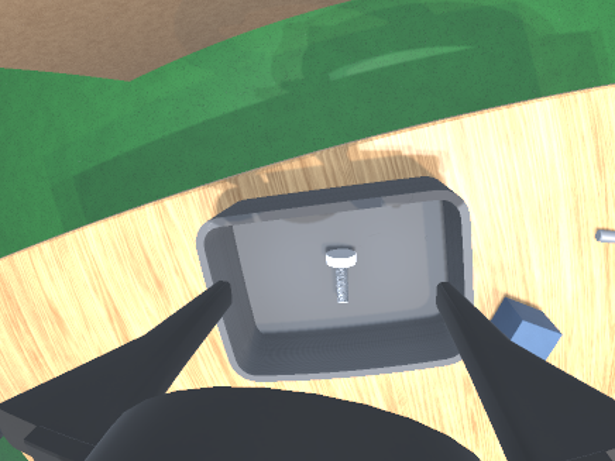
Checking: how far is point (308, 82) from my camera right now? About 37.6in.
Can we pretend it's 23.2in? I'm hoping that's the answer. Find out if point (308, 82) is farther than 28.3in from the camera Yes.
